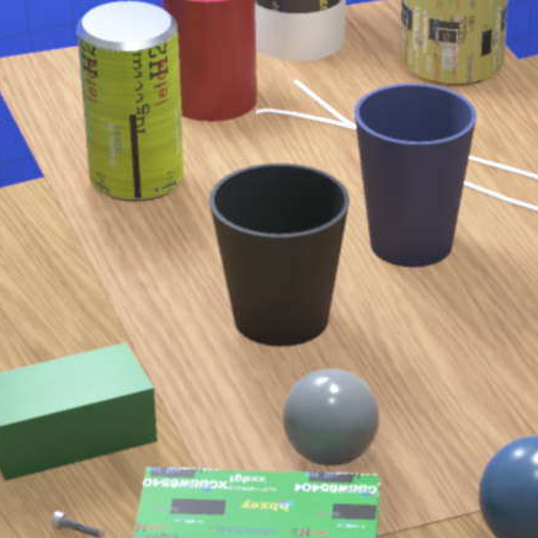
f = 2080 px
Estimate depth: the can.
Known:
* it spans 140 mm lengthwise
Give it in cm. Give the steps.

Physical span = 14.0 cm (from the question)
Opposite edges: (126, 1), (135, 200)
Span in pixels = sqrt((135 - 126)**2 + (200 - 1)**2) = 199 px
Distance from the camera = focal length * physical span / span in pixels = 2080 * 14.0 / 199 = 146.3 cm
